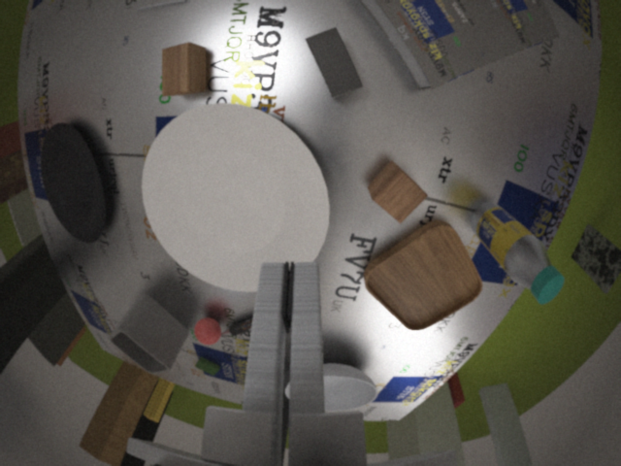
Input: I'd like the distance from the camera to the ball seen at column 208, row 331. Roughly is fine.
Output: about 0.32 meters
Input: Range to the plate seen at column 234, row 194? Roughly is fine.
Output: about 0.24 meters
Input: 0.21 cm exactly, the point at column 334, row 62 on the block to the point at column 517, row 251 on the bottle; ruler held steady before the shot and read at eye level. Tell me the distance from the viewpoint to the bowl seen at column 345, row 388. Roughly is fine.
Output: about 0.41 meters
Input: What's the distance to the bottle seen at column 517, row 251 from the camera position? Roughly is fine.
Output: about 0.16 meters
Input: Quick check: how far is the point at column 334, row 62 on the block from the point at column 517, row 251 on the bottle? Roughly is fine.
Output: Roughly 0.21 meters. The 0.21 cm figure must have the wrong number or unit.
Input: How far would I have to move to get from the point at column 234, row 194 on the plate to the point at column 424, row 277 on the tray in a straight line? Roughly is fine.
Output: about 0.24 meters
